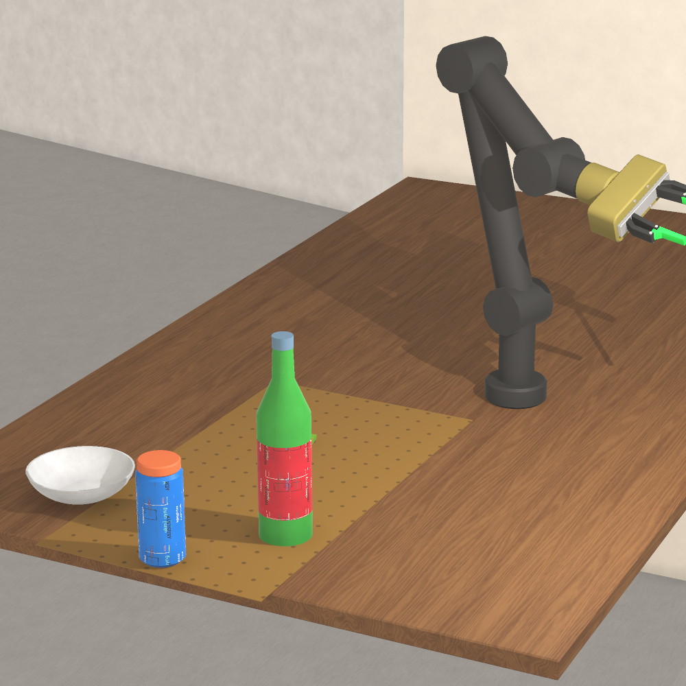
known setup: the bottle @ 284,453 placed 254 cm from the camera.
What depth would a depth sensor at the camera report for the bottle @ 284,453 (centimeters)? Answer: 254 cm, as you mentioned.
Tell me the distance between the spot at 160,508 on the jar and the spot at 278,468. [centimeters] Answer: Straight line: 16 cm.
